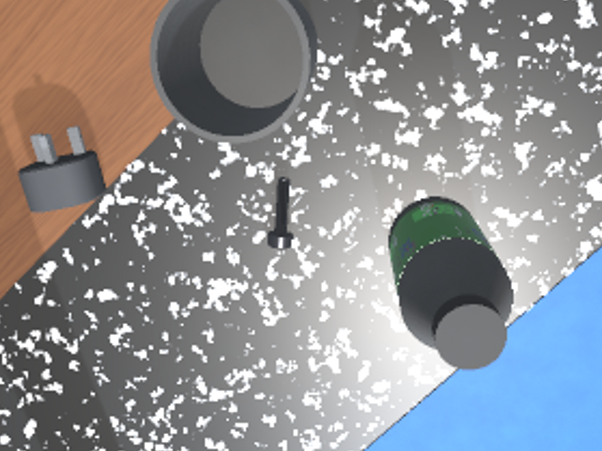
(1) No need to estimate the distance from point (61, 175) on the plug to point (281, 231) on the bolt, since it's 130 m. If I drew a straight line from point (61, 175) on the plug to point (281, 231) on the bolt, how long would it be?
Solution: About 127 mm, going by the photo. Is 130 m a typo?
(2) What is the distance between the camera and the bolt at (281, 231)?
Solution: 475 mm
